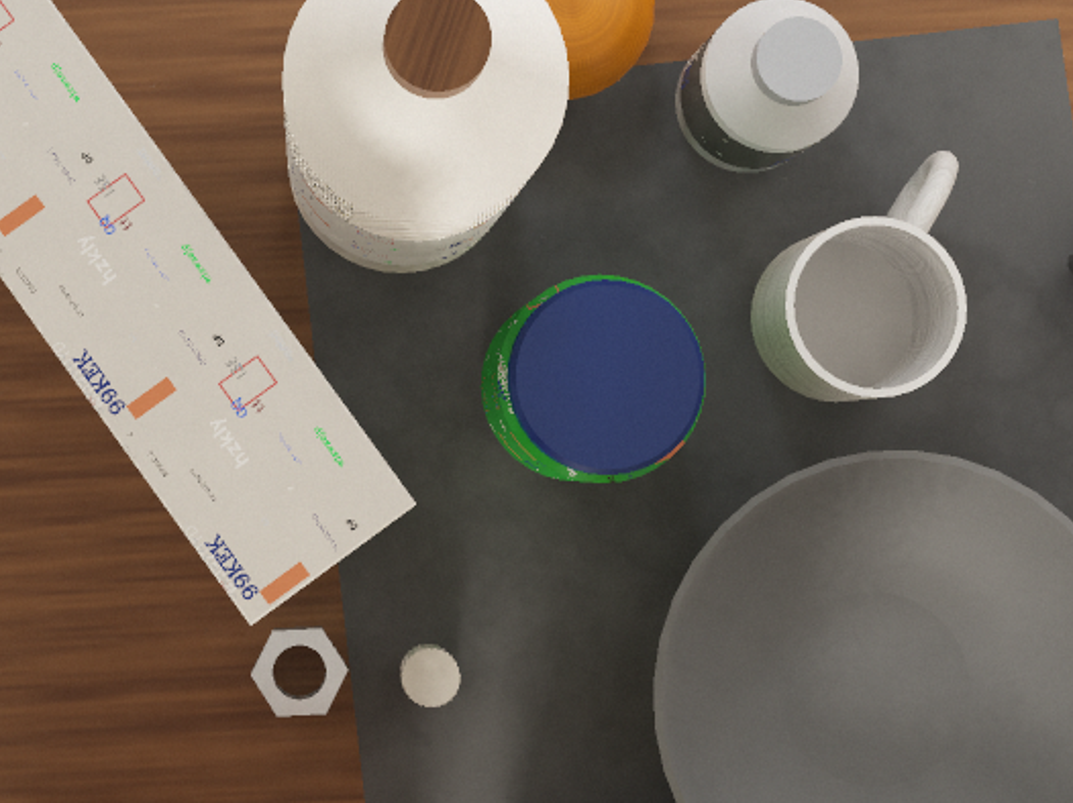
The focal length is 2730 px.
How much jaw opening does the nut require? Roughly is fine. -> 3 cm
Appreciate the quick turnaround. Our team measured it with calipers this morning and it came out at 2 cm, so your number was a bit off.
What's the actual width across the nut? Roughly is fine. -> 2 cm
